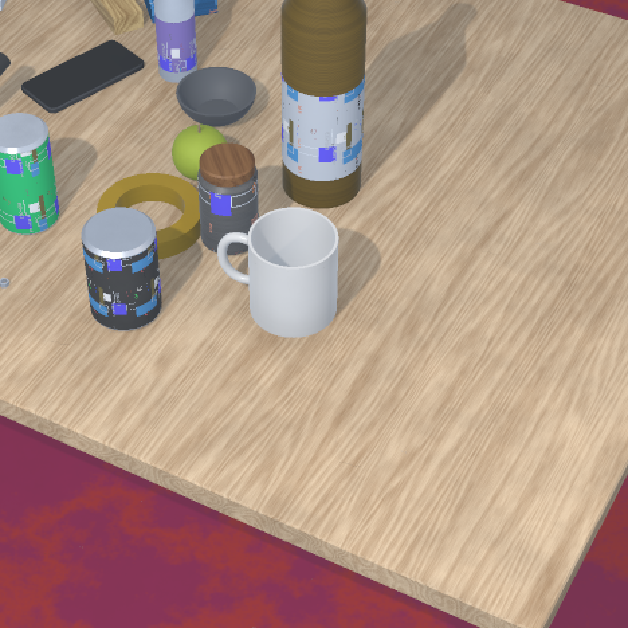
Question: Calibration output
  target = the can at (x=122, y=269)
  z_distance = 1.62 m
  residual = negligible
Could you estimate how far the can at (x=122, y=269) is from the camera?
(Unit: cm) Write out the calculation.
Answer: Distance ≈ 162.0 cm, as given
There's nothing to calculate: the depth is 162.0 cm.
